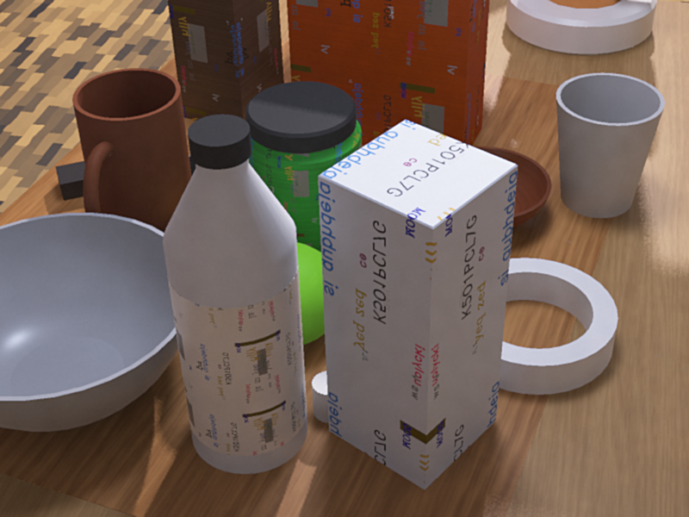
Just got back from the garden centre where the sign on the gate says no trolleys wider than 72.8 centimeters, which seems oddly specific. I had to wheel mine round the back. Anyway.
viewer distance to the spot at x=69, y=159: 90.6 centimeters
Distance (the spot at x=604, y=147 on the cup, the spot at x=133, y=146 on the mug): 32.5 centimeters
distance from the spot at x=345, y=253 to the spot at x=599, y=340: 20.2 centimeters
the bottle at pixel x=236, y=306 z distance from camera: 55.9 centimeters
